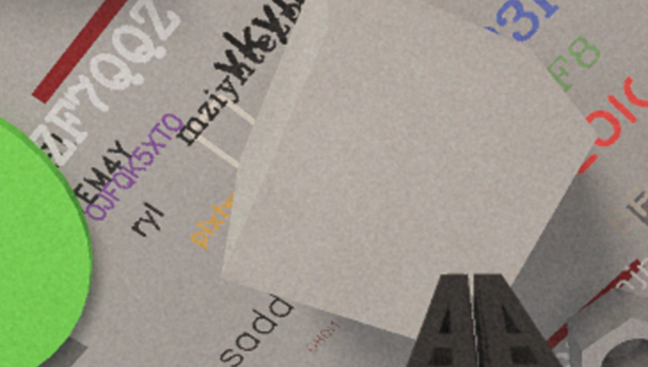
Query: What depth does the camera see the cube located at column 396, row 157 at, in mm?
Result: 179 mm.
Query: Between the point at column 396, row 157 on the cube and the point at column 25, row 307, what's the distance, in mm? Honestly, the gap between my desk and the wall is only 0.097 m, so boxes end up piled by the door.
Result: 136 mm.
